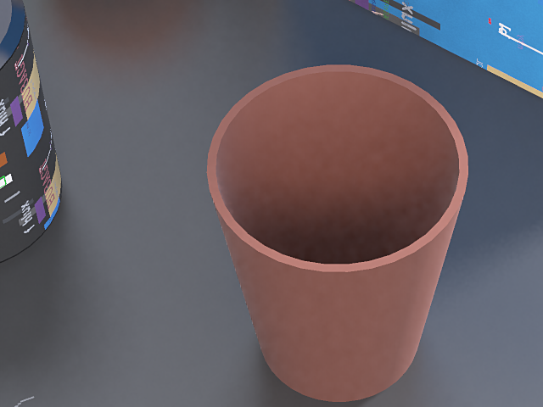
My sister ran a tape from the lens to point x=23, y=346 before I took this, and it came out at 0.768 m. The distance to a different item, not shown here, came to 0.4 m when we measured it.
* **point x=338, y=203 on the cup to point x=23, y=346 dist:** 0.149 m
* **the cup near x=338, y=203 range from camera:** 0.752 m
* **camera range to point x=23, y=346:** 0.768 m
